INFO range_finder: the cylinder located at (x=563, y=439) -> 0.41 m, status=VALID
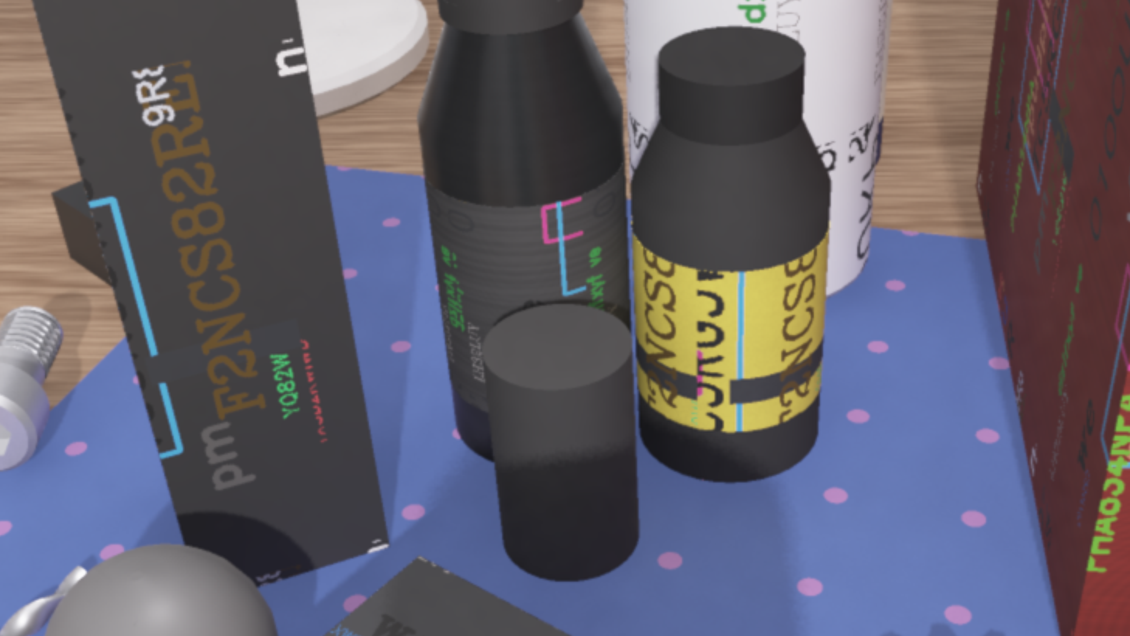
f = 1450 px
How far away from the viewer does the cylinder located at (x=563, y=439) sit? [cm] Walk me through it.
Distance ≈ 41.0 cm (your figure)
There's nothing to calculate: the depth is 41.0 cm.
